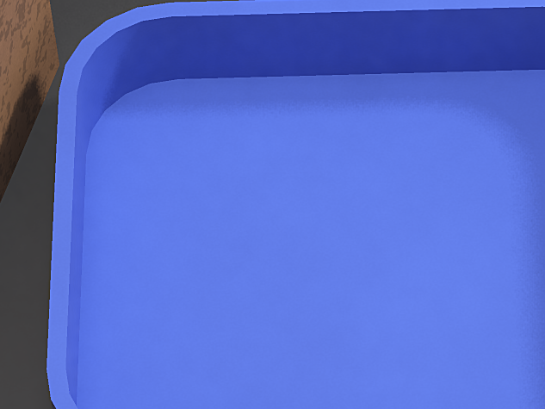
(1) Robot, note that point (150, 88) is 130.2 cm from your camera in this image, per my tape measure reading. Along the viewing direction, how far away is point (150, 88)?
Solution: 130.2 cm
